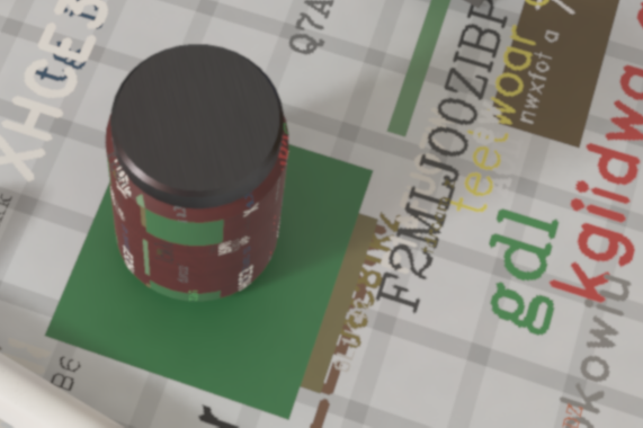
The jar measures 7.3 centimeters across.
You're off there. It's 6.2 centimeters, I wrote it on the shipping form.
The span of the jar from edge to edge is 6.2 centimeters.
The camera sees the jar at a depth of 51.2 centimeters.
